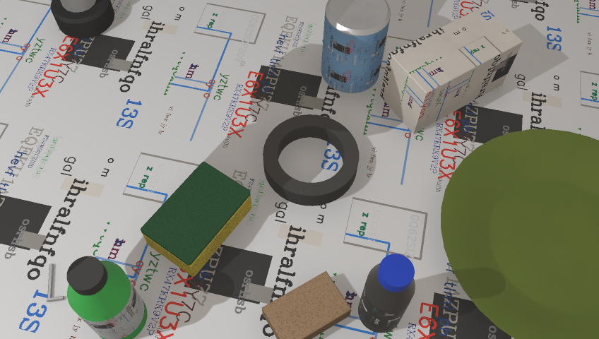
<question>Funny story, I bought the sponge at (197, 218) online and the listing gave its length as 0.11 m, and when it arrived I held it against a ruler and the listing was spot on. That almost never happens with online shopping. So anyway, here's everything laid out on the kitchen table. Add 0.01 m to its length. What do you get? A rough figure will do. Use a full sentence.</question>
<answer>That would be 0.12 m.</answer>
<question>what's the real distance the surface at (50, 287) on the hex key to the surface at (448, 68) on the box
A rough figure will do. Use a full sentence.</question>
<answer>The straight-line distance between the surface at (50, 287) on the hex key and the surface at (448, 68) on the box is 0.51 m.</answer>
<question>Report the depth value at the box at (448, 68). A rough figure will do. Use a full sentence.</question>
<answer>Along the camera's viewing axis, the box at (448, 68) is 0.7 m out.</answer>
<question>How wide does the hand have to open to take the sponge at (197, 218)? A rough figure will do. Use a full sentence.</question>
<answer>The width across the sponge at (197, 218) works out to 0.08 m.</answer>
